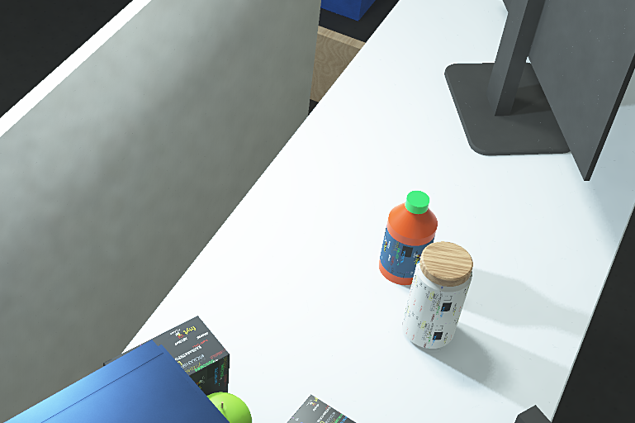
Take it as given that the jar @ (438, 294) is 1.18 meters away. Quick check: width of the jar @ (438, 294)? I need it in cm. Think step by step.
Depth ≈ 118.0 cm (your figure)
Edges: (411, 287), (463, 303)
Size in the image = √((463 - 411)² + (303 - 287)²) = 54 px
Focal length ≈ 1020 px
Actual size = depth × size in the image / focal length = 118.0 × 54 / 1020 = 6.2 cm
